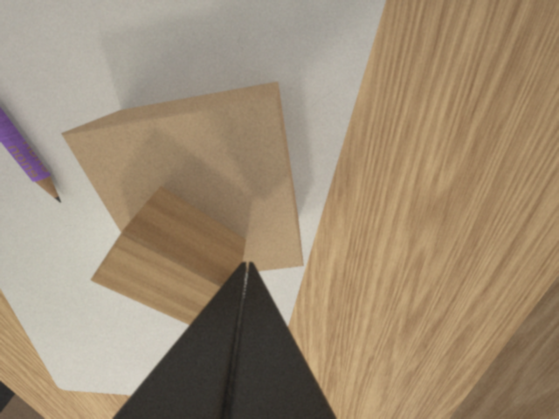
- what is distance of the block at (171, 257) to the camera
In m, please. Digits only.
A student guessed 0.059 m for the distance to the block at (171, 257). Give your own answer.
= 0.09
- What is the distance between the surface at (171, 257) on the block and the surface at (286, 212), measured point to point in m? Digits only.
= 0.053
